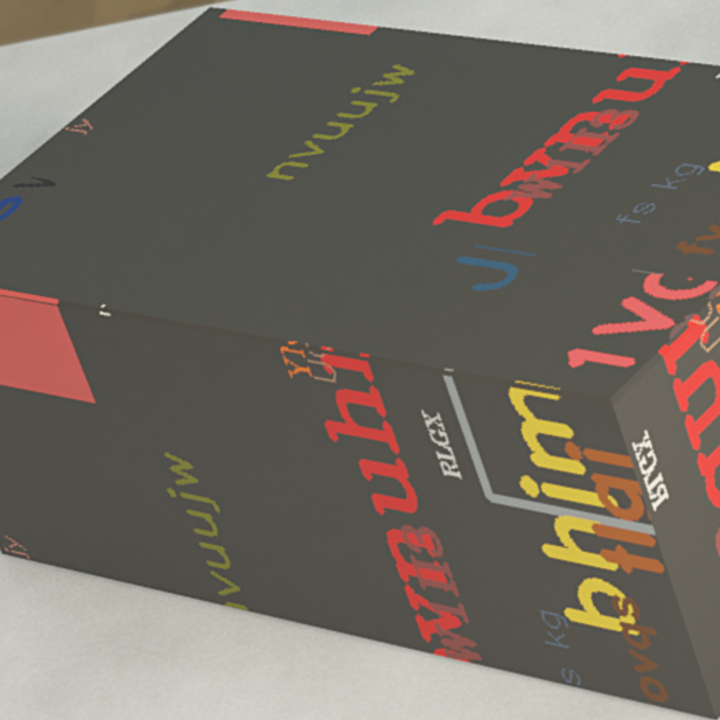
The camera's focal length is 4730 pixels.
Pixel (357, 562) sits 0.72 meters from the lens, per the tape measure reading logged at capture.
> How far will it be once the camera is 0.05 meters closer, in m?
That comes to 0.67 meters.
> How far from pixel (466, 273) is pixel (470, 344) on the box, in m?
Straight line: 0.021 meters.
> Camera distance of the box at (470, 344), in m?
That's 0.682 meters.
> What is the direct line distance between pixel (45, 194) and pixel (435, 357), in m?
I get 0.105 meters.
